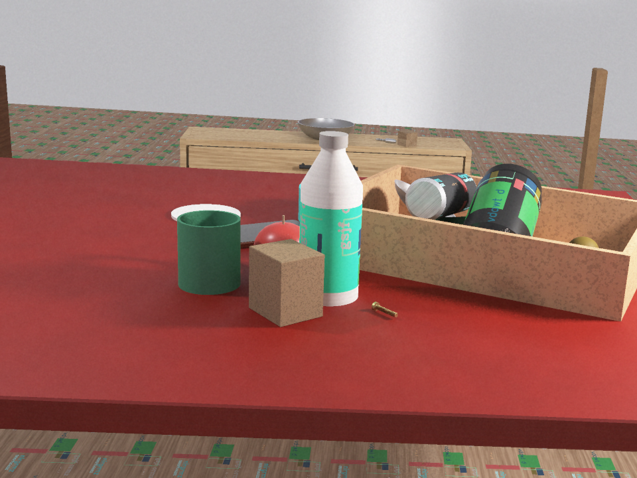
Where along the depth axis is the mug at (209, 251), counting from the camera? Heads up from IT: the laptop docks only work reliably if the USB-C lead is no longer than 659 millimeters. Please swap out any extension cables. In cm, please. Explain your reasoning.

True size ≈ 6.5 cm
Endpoints: (178, 252), (240, 252)
Size in pixels = 240 − 178 = 62 px
Focal length ≈ 860 px
Distance from the camera = focal length × true size ÷ size in pixels = 860 × 6.5 ÷ 62 = 90.2 cm
